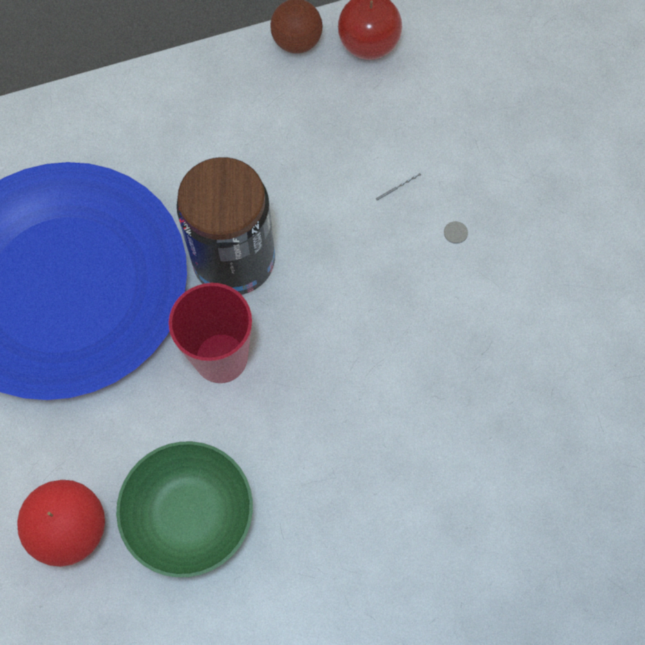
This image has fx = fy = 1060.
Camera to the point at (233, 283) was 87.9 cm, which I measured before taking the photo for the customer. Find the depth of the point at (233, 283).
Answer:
87.9 cm
